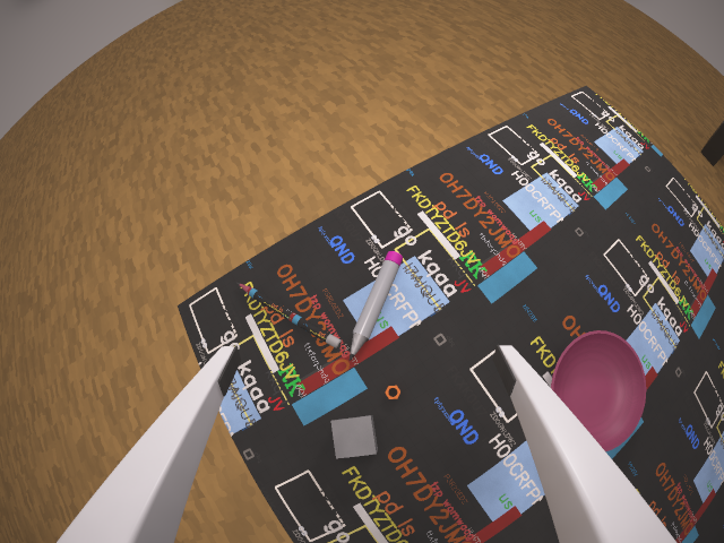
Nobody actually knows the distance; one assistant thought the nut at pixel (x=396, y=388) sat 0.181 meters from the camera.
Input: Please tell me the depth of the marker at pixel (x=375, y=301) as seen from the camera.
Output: 0.325 meters
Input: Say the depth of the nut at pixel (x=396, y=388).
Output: 0.3 meters
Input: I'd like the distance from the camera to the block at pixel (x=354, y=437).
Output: 0.264 meters
